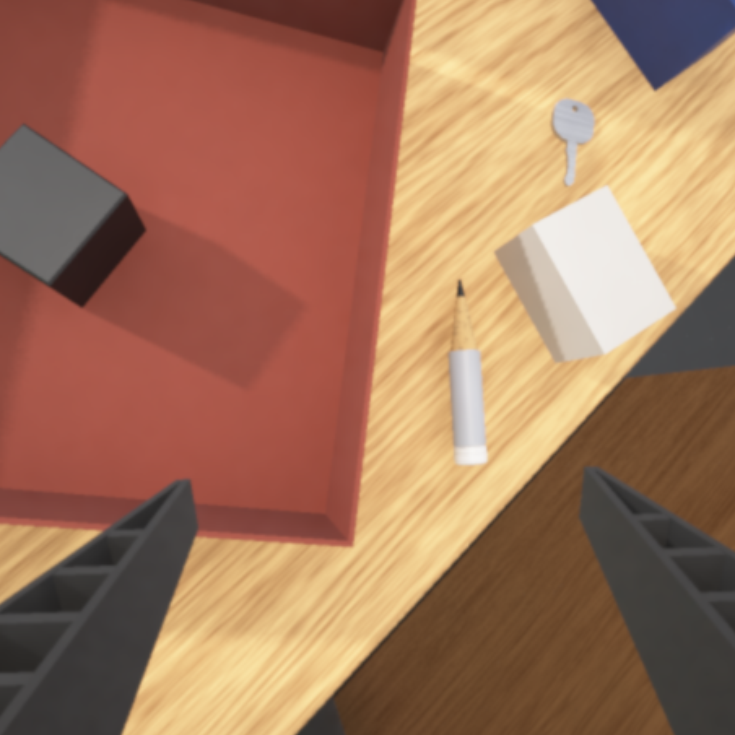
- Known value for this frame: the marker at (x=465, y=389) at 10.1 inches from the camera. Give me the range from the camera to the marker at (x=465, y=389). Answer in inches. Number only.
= 10.1
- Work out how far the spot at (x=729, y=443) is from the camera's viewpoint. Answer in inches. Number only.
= 25.3
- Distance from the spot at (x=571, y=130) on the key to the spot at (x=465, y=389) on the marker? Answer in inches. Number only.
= 6.3
